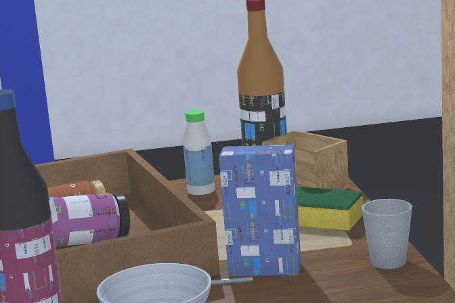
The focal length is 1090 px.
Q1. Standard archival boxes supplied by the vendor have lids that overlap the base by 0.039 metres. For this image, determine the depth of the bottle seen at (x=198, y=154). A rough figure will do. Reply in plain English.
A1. Along the camera's viewing axis, the bottle seen at (x=198, y=154) is 1.8 metres out.

